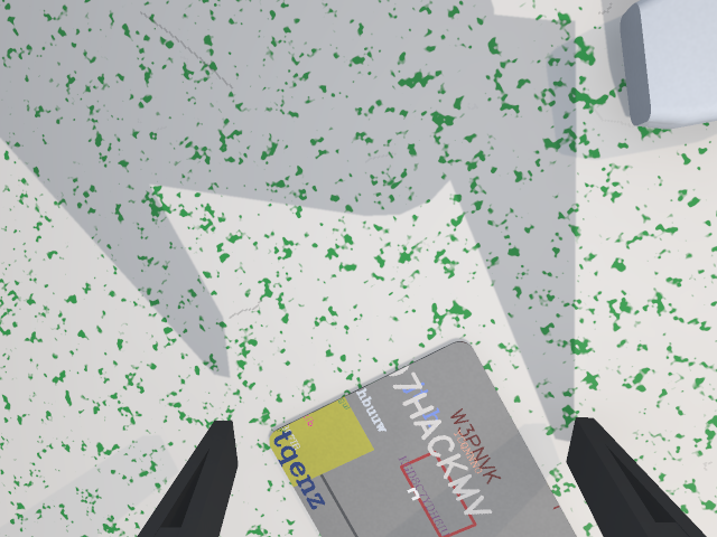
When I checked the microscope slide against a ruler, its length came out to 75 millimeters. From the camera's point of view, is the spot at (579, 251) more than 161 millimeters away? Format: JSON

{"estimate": false}

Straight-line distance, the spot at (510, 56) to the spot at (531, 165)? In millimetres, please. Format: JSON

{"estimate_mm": 23}

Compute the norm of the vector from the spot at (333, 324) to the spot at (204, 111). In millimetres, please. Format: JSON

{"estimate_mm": 57}

